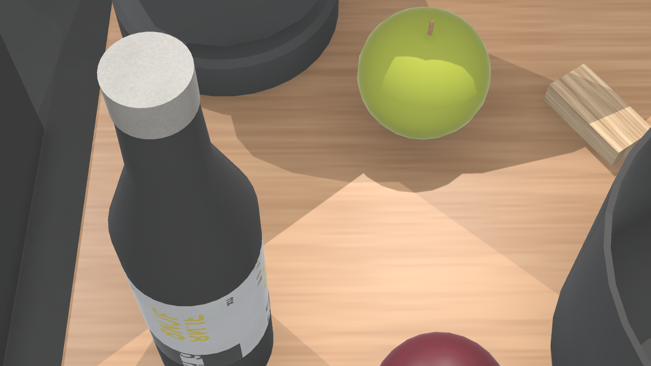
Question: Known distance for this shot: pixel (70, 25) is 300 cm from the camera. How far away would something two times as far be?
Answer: 600 cm

